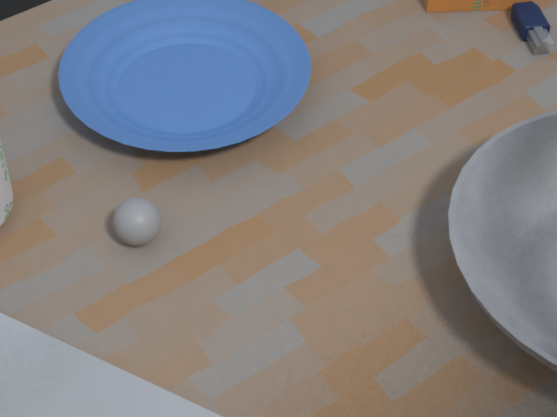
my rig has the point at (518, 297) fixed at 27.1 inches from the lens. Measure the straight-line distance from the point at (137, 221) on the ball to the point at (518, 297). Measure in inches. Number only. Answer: 9.5
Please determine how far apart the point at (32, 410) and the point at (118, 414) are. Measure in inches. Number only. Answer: 1.9
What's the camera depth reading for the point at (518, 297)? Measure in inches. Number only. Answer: 27.1
